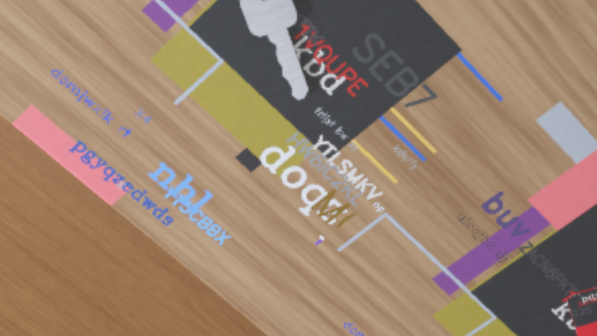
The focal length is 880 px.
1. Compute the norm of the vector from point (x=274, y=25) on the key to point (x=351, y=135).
Approximately 6.3 cm.
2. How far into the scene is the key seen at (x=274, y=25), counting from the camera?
Approximately 35.9 cm.
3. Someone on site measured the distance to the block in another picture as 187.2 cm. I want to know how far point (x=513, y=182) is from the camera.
Approximately 40.7 cm.
